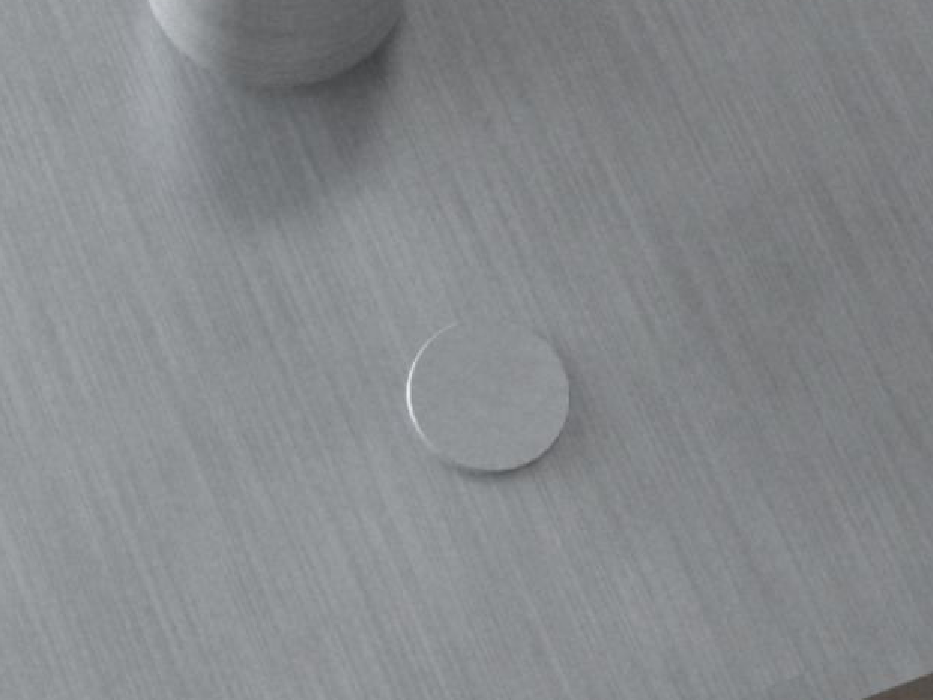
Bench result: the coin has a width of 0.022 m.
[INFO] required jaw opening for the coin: 0.022 m.
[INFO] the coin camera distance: 0.394 m.
